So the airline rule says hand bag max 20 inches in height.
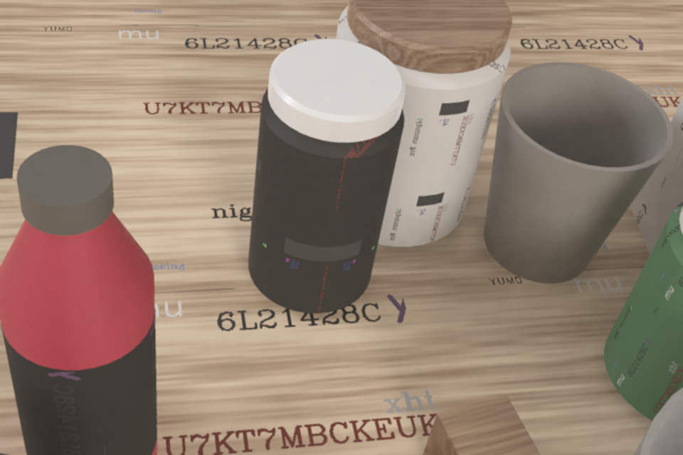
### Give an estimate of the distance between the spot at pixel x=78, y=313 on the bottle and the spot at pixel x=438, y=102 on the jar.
8.5 inches

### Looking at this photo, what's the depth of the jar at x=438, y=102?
18.3 inches

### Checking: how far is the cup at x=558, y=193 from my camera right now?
18.9 inches

